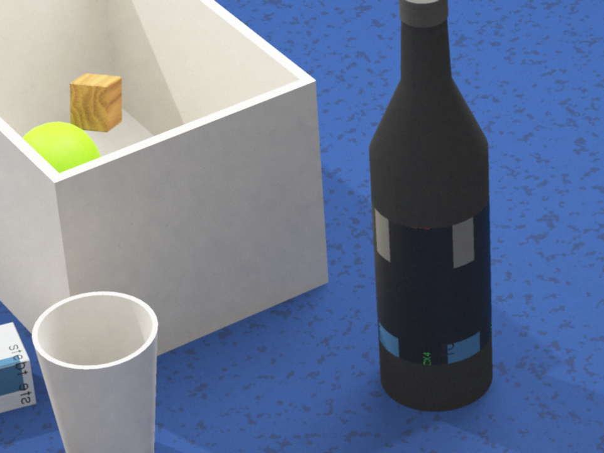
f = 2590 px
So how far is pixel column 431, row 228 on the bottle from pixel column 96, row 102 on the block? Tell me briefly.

They're about 0.34 m apart.

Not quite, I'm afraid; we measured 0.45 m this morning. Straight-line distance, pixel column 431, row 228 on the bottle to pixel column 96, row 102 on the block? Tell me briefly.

0.45 m

